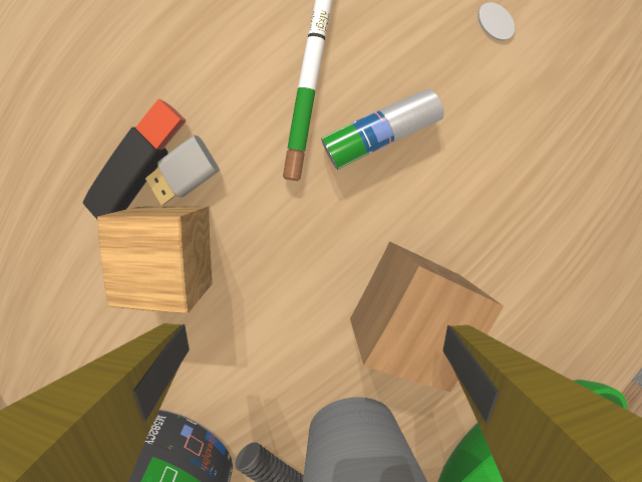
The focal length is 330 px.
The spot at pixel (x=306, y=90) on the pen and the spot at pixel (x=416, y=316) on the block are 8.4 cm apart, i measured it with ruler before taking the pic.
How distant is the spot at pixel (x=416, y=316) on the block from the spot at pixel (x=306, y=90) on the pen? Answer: 8.4 cm
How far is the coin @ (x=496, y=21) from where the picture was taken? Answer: 10.8 cm
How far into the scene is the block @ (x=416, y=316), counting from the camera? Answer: 9.5 cm
